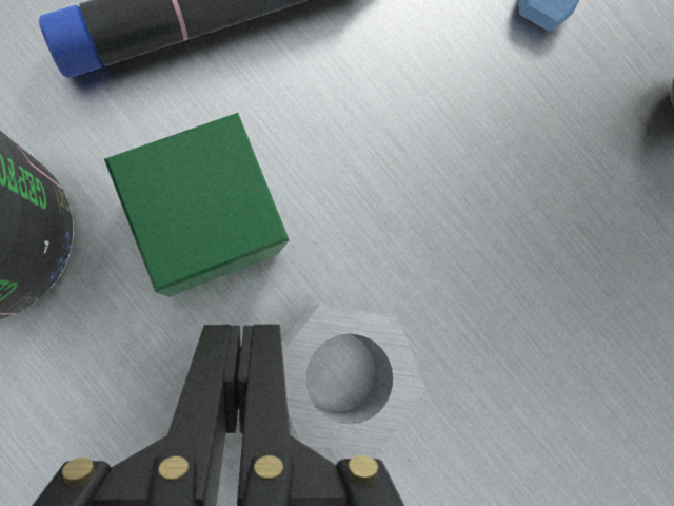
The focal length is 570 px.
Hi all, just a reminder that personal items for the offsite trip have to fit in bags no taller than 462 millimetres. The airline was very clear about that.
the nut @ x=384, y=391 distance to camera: 166 millimetres
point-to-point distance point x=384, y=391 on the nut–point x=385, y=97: 96 millimetres
